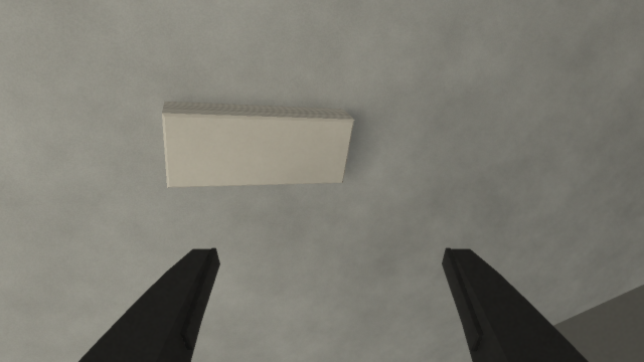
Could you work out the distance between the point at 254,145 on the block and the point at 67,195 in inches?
Around 4.2in.
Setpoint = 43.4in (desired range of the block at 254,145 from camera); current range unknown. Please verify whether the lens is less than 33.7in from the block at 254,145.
Yes
